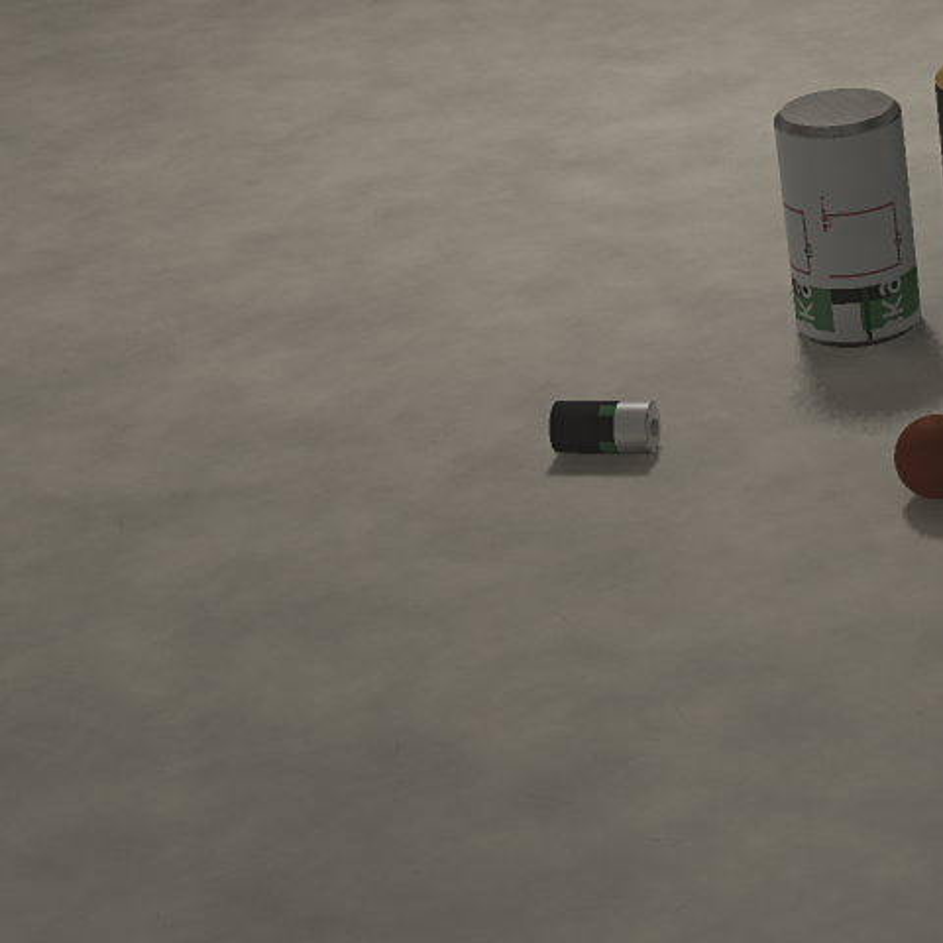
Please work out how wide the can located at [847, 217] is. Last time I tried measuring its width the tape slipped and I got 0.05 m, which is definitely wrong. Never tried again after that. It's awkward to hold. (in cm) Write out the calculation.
Depth ≈ 180.1 cm
Edge pixels: (787, 224), (910, 211)
Apparent size = √((910 - 787)² + (224 - 211)²) = 124 px
Focal length ≈ 3500 px
Actual size = depth × apparent size / focal length = 180.1 × 124 / 3500 = 6.4 cm
